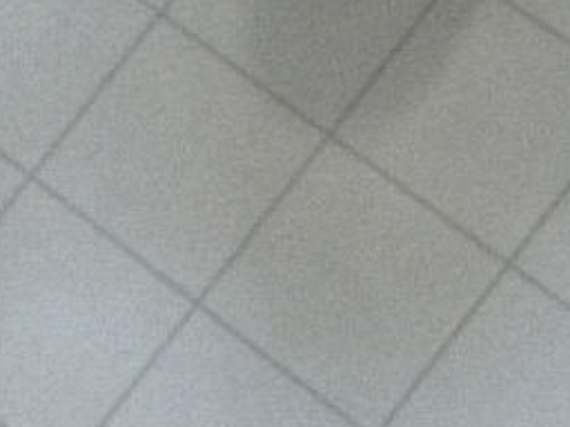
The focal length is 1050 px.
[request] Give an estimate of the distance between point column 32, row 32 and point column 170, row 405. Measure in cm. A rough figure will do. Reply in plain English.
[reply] Straight line: 6cm.
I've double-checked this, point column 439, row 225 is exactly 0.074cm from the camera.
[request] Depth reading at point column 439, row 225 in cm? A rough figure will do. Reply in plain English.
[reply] 0.074cm can't be right. It looks like about 16cm.
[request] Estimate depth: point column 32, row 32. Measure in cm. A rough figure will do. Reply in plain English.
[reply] Maybe 16cm.
